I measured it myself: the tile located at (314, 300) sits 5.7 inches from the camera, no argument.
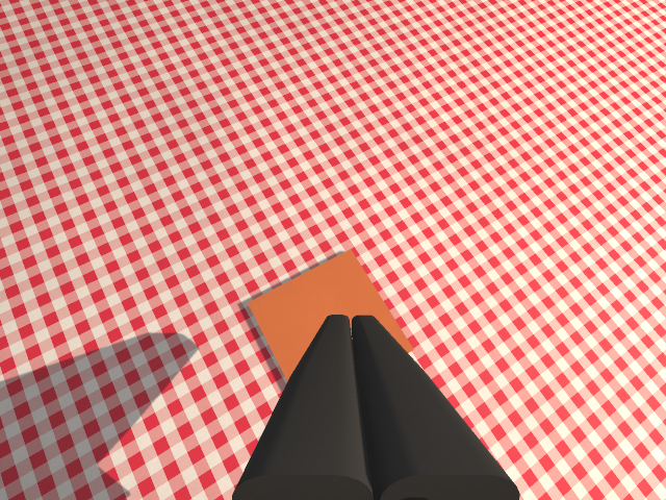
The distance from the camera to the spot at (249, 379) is 5.3 inches.
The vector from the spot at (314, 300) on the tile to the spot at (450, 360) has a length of 2.3 inches.
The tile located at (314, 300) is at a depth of 5.7 inches.
